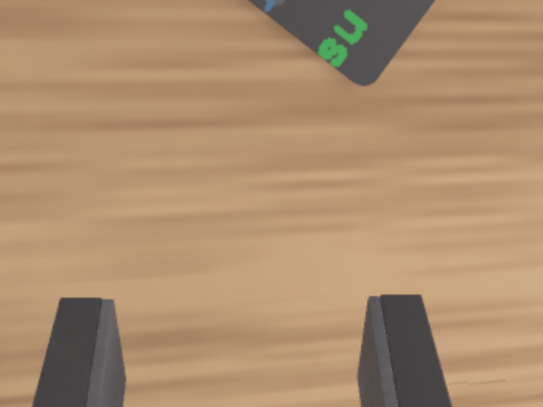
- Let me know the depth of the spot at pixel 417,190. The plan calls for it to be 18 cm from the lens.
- Around 17.2 cm.
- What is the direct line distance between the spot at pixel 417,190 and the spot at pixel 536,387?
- It's about 5.8 cm.
